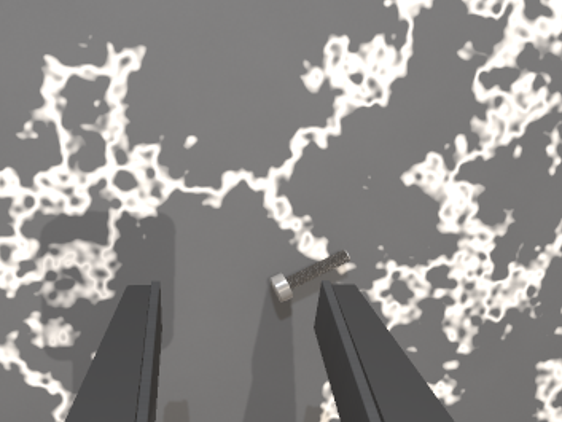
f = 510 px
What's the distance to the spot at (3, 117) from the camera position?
12.5 centimetres.
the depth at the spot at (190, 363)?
14.8 centimetres.
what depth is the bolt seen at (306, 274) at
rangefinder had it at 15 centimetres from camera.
15 centimetres.
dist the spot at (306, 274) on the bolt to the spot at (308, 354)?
2.8 centimetres.
